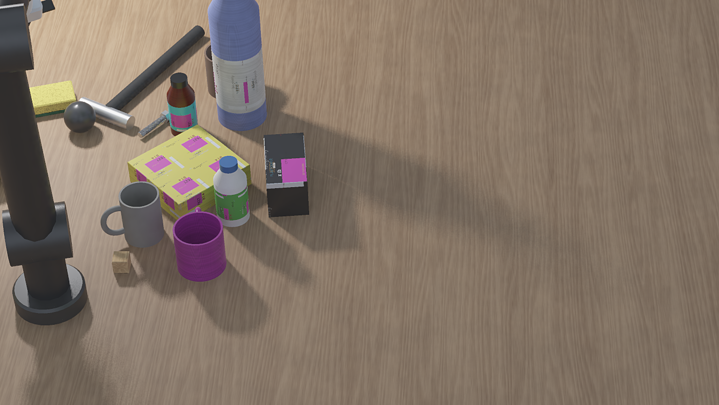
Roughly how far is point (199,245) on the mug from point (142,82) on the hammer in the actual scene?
0.52 metres

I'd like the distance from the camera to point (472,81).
3.03 metres

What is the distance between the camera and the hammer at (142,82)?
3.01 metres

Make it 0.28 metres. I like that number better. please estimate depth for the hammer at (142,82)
3.01 metres

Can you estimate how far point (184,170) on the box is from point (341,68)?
0.43 metres

